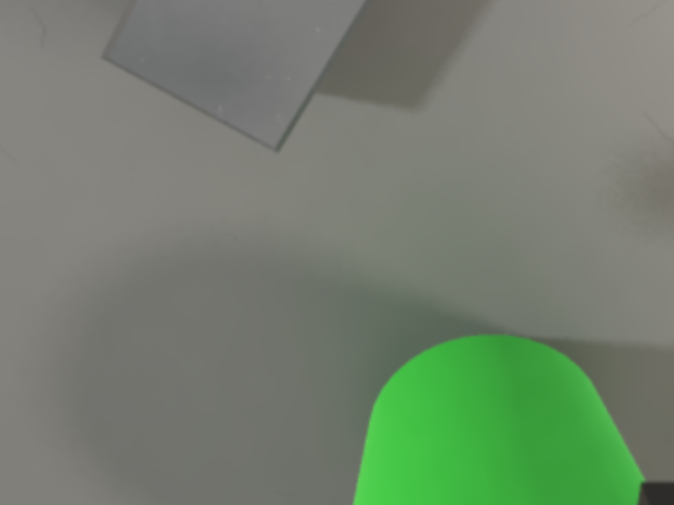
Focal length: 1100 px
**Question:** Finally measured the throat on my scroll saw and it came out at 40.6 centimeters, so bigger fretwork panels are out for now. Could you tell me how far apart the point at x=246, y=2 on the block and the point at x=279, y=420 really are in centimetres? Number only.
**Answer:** 11.5

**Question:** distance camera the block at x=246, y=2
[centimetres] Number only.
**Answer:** 17.9

